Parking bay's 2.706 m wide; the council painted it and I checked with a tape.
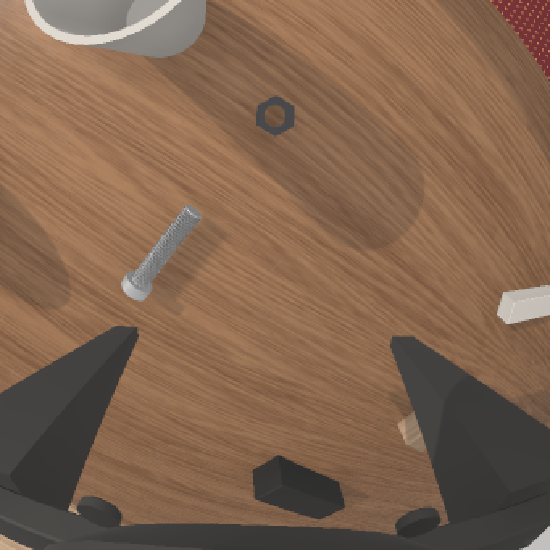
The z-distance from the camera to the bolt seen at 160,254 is 0.189 m.
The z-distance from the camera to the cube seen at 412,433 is 0.275 m.
